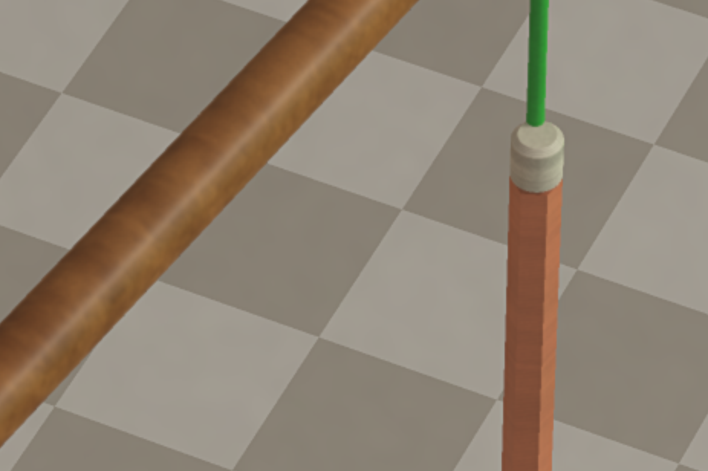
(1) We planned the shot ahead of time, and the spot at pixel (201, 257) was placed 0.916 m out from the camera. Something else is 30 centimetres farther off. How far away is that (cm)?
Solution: 121.6
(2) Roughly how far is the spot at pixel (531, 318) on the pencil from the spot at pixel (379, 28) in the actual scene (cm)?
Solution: 7.7
